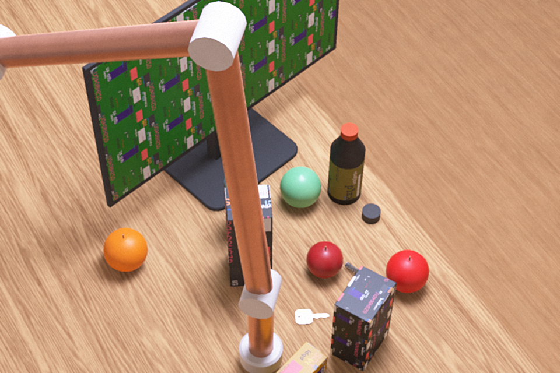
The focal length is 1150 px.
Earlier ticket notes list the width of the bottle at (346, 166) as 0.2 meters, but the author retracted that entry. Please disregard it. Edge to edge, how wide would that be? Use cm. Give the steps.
Depth ≈ 200.8 cm
Opposite edges: (329, 162), (363, 165)
Apparent span = √((363 - 329)² + (165 - 162)²) = 34 px
Real span = depth × apparent span / focal length = 200.8 × 34 / 1150 = 5.9 cm
